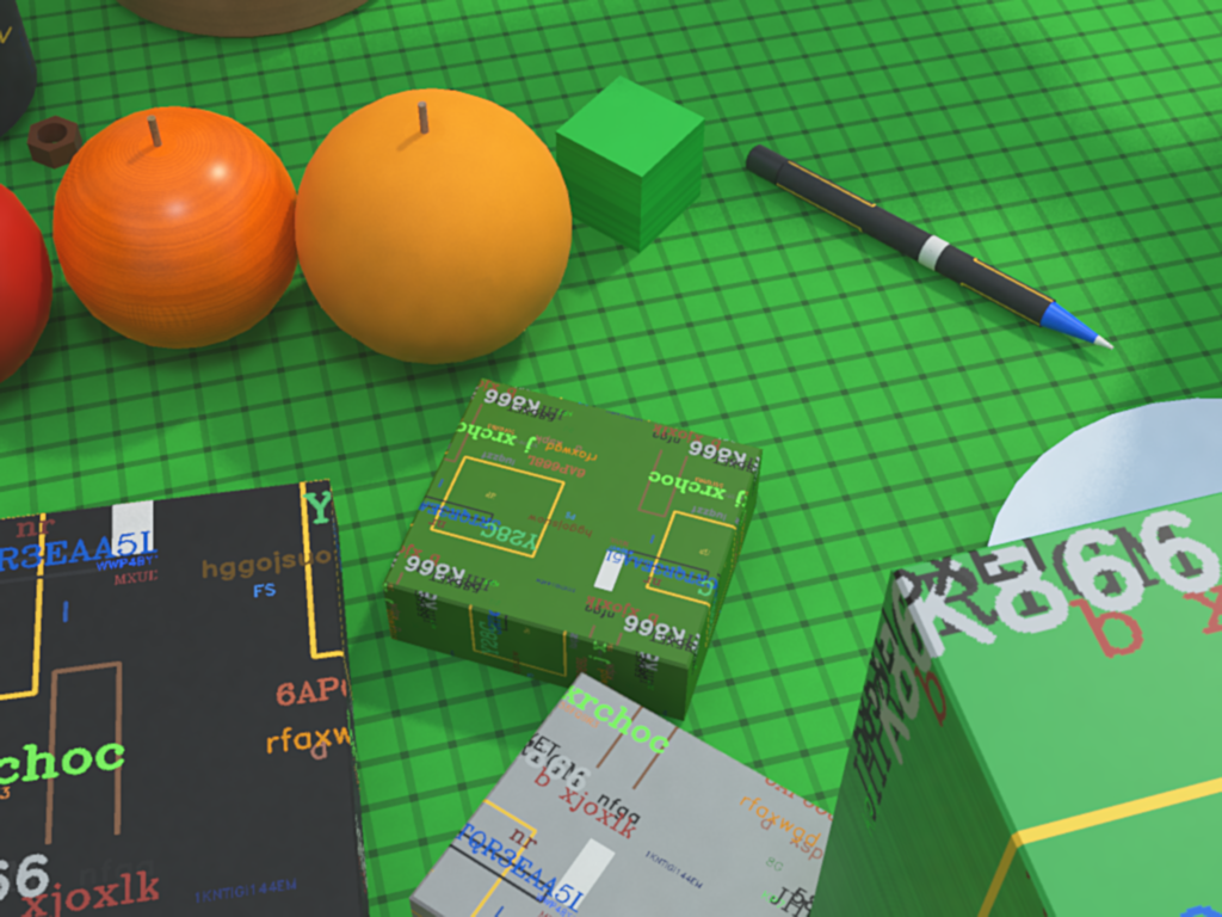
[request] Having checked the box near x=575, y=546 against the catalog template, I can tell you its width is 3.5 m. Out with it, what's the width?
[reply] That 3.5 m doesn't fit this picture. I'd estimate 3.5 in.
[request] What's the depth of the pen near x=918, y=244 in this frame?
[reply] Roughly 22.9 in
